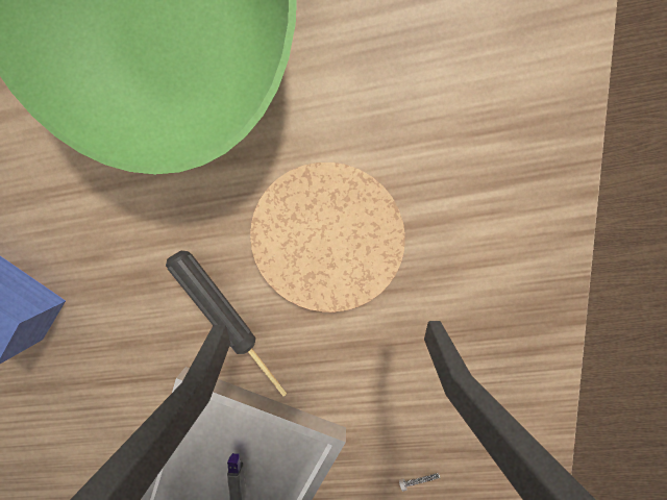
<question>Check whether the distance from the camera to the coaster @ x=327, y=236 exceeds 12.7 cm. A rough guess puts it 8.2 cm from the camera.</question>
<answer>yes</answer>
